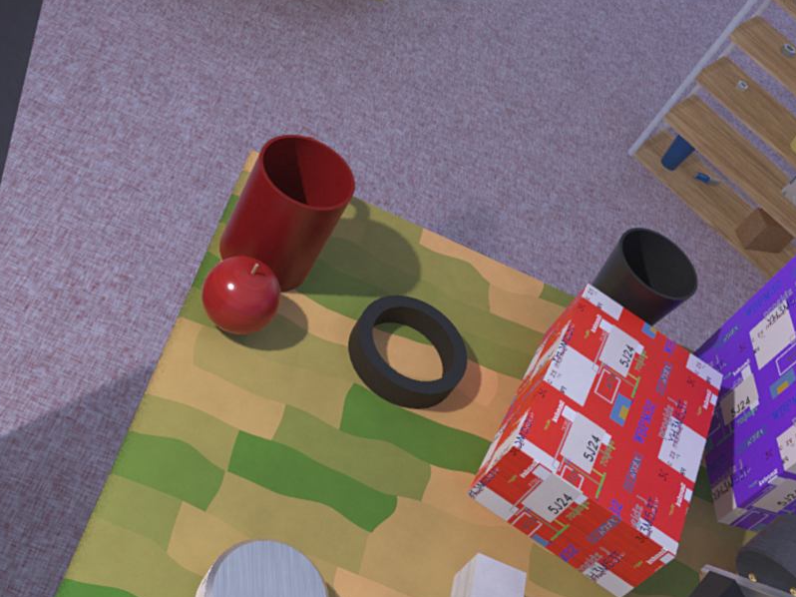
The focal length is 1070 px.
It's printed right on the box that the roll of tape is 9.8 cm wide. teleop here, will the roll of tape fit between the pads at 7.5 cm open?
No.
